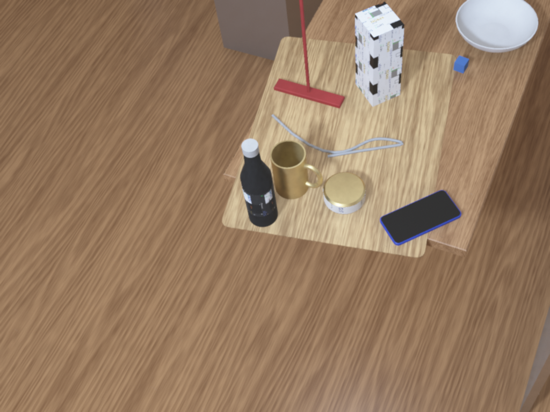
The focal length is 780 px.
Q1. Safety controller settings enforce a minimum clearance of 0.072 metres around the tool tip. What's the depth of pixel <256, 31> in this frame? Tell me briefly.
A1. Seen from the camera, pixel <256, 31> lies at a depth of 2.65 metres.

